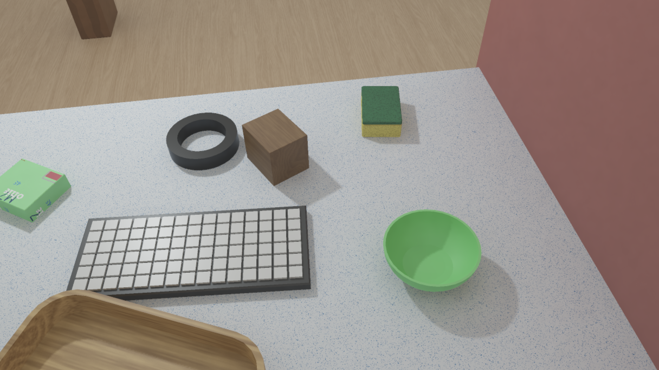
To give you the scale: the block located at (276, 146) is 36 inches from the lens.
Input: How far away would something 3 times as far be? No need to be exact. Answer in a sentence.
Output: Going by the figure you gave, it's 108 inches.
